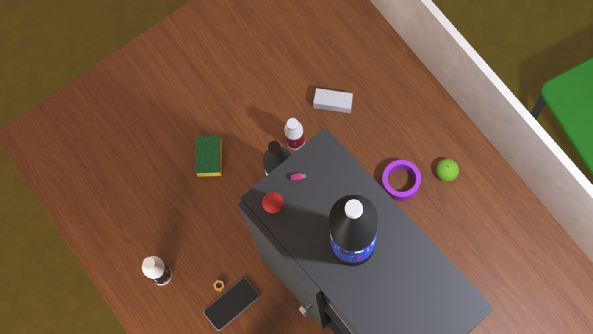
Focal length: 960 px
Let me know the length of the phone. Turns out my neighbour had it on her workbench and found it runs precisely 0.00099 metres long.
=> Roughly 0.14 metres. The 0.00099 metres figure must have the wrong number or unit.
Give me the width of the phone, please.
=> approximately 0.07 metres
